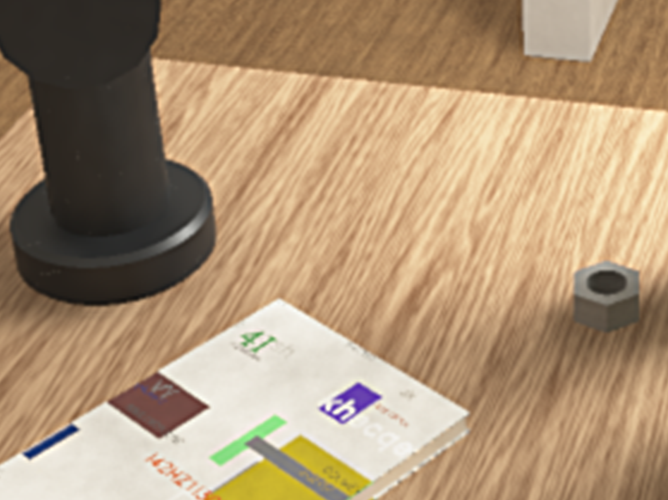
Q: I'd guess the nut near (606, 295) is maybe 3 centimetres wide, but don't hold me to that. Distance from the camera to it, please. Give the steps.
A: Real size ≈ 3.6 cm
Endpoints: (575, 296), (638, 296)
Size in pixels = 638 − 575 = 63 px
Focal length ≈ 1890 px
Depth = focal length × real size ÷ size in pixels = 1890 × 3.6 ÷ 63 = 108.0 cm
